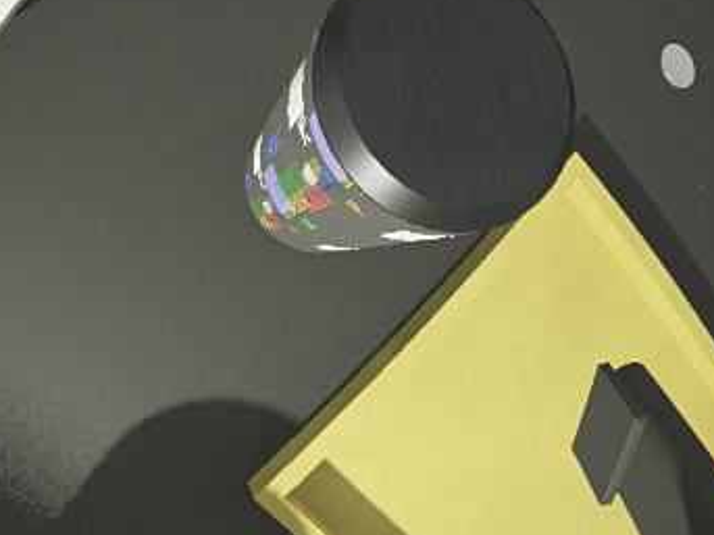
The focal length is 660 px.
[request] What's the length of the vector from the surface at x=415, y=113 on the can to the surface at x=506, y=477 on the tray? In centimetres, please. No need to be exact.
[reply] 19 cm
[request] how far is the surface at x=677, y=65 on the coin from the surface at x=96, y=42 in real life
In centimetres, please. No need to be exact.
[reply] 26 cm
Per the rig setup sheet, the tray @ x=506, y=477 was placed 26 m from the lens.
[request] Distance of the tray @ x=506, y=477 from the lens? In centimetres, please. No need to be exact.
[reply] About 26 cm, going by the photo. Is 26 m a typo?
